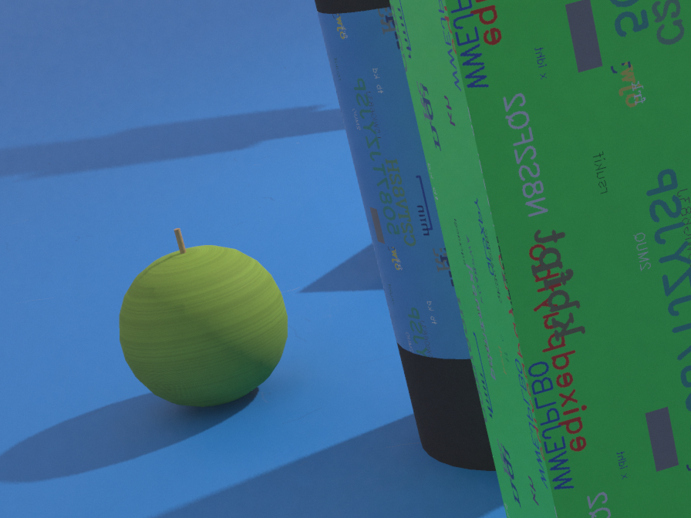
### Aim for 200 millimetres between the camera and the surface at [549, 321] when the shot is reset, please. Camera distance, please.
about 326 millimetres

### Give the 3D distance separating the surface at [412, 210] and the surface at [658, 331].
about 174 millimetres

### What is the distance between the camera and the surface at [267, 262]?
about 835 millimetres

